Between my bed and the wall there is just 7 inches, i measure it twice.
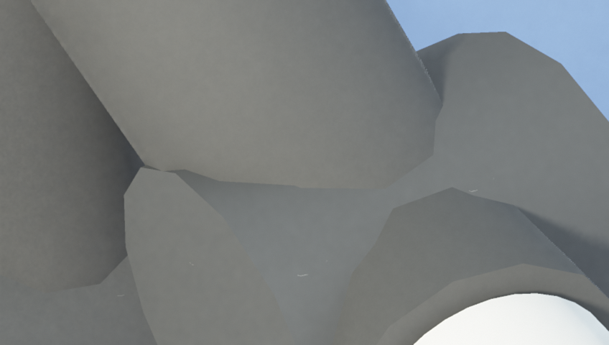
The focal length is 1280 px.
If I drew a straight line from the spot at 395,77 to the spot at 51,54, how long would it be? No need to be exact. approx. 4 inches
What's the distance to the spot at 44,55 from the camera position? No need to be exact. approx. 14 inches
